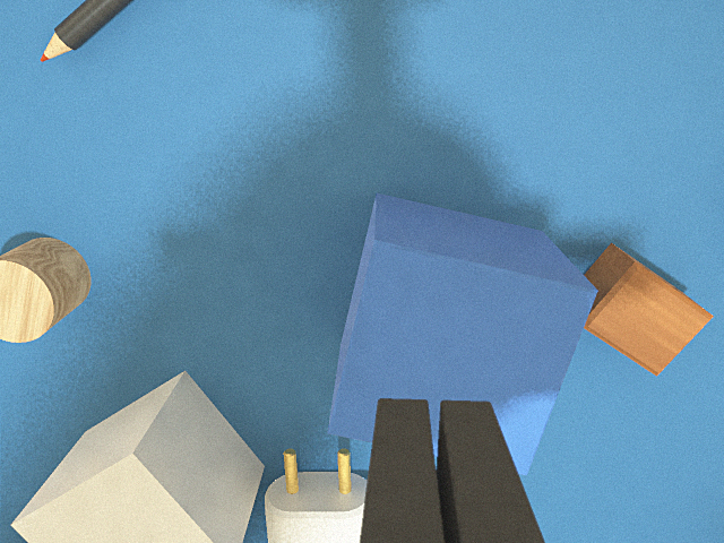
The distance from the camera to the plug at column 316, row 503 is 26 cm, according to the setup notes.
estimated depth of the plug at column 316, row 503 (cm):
26
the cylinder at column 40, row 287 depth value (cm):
22
